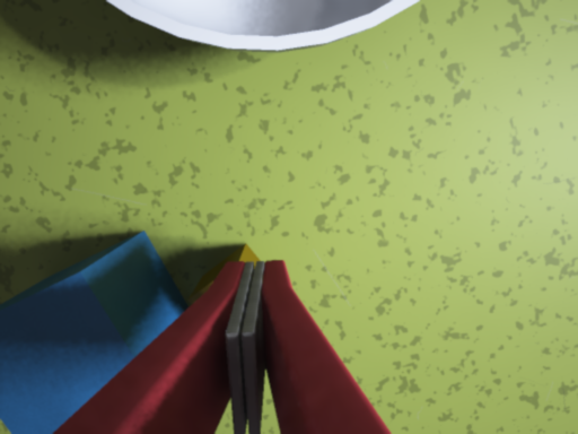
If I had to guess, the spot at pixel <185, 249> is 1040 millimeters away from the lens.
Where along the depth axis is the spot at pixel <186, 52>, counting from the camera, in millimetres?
136 millimeters
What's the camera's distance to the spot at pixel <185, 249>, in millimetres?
152 millimeters
